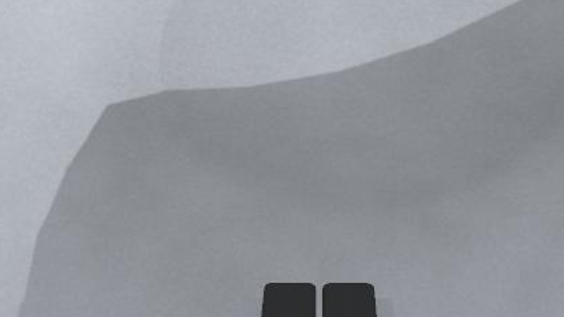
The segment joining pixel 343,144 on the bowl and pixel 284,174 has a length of 1.5 cm.
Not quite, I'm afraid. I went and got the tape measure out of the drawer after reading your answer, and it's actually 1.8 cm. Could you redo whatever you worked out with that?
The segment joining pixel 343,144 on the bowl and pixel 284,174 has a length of 1.8 cm.
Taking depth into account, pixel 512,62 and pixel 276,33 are 4.9 cm apart.
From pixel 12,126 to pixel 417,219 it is 10 cm.
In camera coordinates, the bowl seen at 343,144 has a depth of 18.1 cm.
